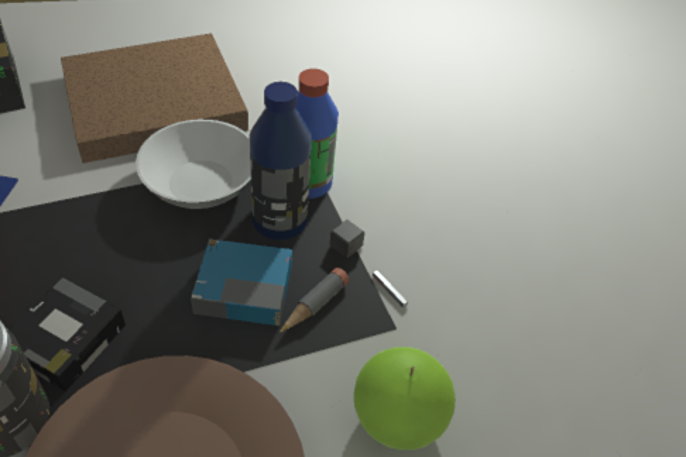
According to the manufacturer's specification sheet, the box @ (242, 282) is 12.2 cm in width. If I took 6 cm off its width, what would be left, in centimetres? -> 6.2 cm.
